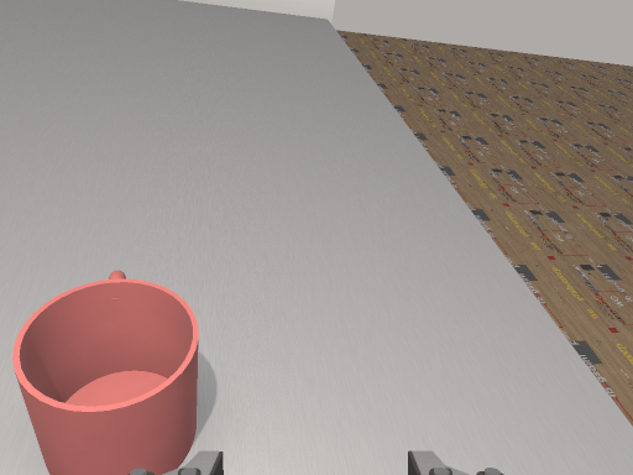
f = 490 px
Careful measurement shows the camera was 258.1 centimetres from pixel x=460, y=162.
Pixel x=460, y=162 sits 258.1 centimetres from the camera.
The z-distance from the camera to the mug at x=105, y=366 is 33.4 centimetres.
